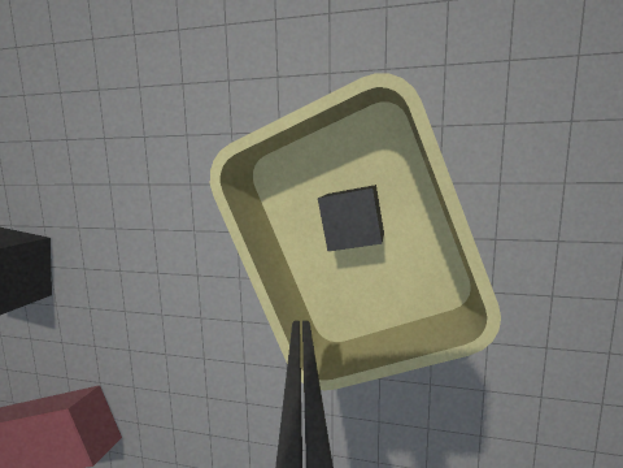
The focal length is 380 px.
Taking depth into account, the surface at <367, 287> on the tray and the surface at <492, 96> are 91 mm apart.
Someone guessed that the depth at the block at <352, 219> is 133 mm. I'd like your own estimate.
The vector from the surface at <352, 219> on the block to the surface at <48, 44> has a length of 174 mm.
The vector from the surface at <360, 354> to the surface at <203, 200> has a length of 101 mm.
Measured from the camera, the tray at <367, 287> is 167 mm away.
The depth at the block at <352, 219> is 141 mm.
